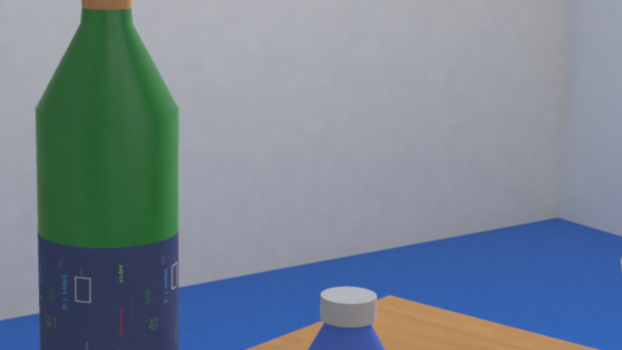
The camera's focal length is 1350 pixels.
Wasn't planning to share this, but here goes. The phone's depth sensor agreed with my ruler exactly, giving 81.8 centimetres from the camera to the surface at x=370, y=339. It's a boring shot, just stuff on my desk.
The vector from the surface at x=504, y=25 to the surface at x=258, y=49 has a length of 120.6 centimetres.
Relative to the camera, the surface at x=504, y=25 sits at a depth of 552.5 centimetres.
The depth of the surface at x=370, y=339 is 81.8 centimetres.
